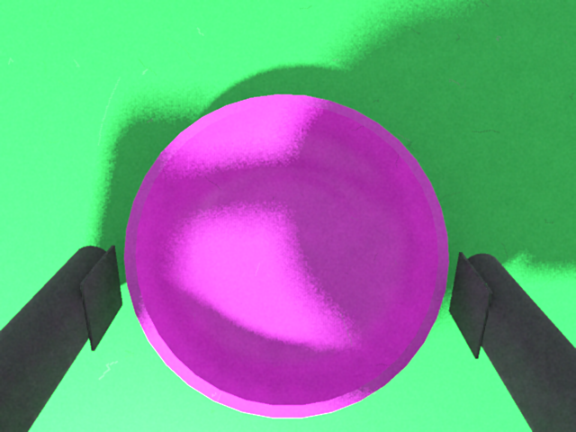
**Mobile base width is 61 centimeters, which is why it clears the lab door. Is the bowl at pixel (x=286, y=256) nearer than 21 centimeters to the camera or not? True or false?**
True.

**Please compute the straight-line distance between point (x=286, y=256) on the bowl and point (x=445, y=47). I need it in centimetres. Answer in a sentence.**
I get 9.6 centimeters.

